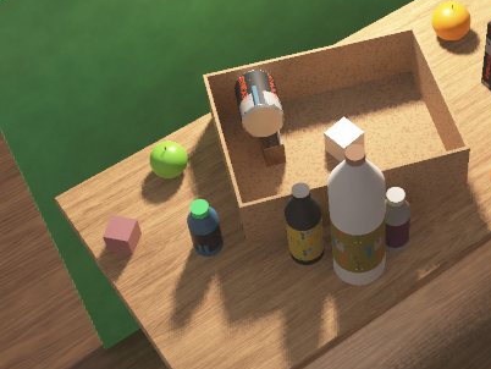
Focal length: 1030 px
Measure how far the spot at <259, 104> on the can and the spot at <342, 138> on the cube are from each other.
0.5 feet.

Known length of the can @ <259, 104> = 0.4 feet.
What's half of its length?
0.2 feet.

